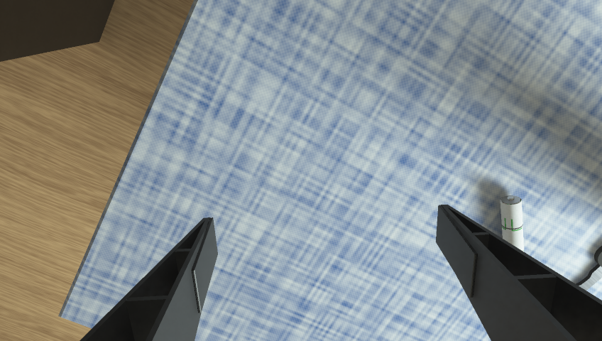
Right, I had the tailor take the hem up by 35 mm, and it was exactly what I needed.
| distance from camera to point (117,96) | 883 mm. |
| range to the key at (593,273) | 258 mm. |
